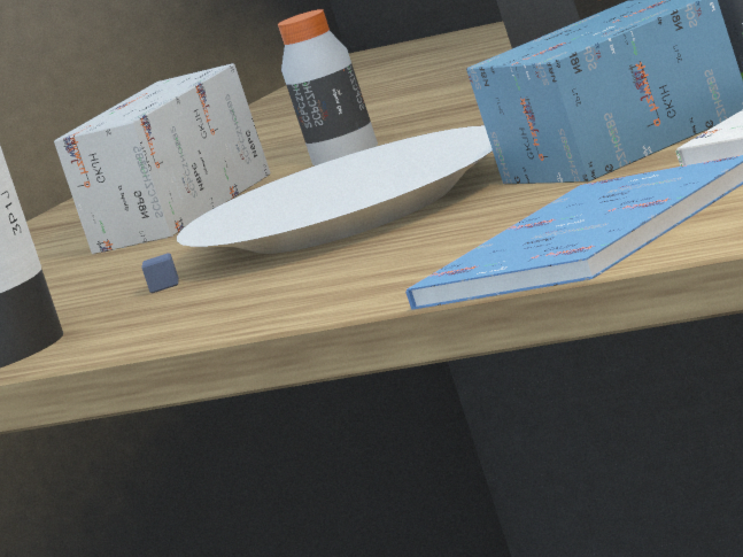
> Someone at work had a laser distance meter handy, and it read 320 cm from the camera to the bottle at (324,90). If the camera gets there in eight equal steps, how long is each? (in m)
0.4 m
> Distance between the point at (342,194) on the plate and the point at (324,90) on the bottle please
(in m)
0.16 m
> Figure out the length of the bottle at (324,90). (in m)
0.09 m
